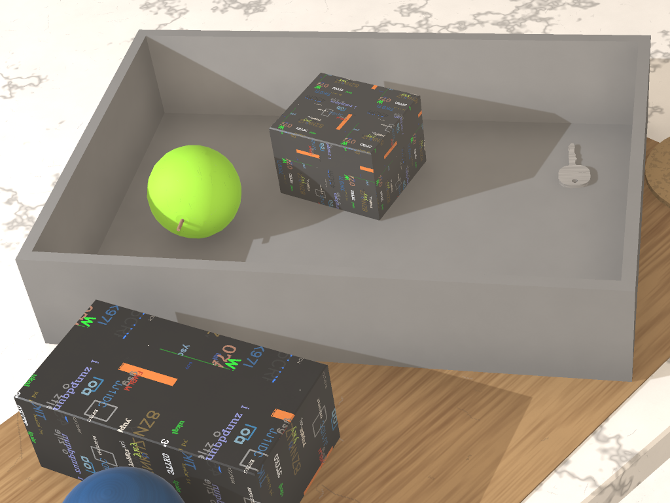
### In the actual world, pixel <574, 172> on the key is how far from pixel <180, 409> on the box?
Roughly 356 mm.

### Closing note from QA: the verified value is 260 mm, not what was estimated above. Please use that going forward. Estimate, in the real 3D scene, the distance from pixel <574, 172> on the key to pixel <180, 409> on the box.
260 mm.

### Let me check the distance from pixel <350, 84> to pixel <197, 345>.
Roughly 195 mm.

